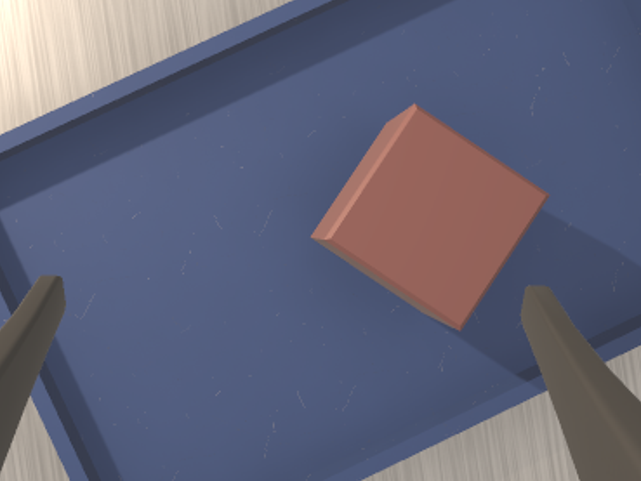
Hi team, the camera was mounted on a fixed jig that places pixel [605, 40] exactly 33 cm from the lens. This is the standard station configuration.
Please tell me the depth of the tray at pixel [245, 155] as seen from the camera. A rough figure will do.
roughly 32 cm

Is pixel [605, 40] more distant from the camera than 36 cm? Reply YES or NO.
NO

